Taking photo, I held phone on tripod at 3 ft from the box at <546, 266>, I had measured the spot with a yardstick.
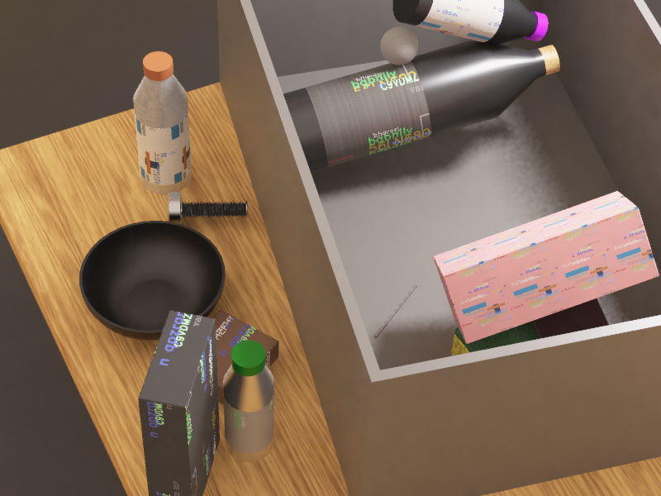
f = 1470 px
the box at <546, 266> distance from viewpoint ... 3 ft
